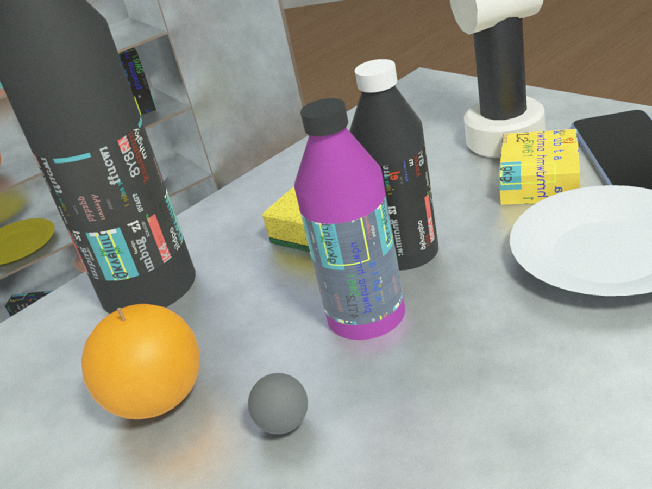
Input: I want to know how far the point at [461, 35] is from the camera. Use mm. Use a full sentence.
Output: Relative to the camera, the point at [461, 35] sits at a depth of 3068 mm.
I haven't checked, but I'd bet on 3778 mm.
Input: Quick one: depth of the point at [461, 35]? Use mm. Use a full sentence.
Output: The point at [461, 35] is at a depth of 3068 mm.
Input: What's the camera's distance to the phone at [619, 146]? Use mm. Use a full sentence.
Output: The z-distance from the camera to the phone at [619, 146] is 720 mm.
